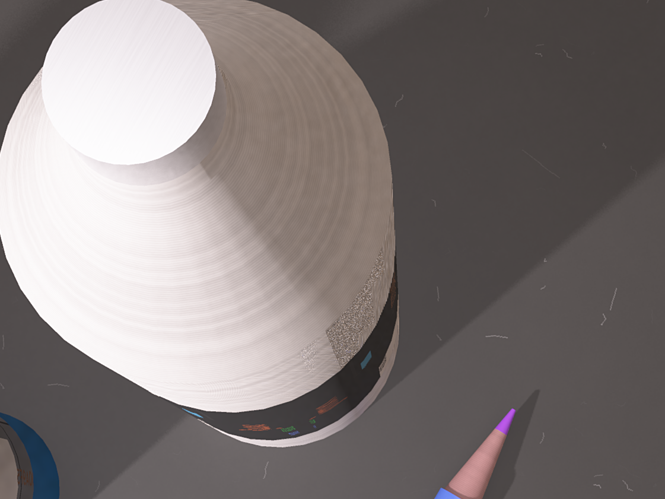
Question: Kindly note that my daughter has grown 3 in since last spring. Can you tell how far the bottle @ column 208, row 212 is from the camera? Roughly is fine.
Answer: about 11 in

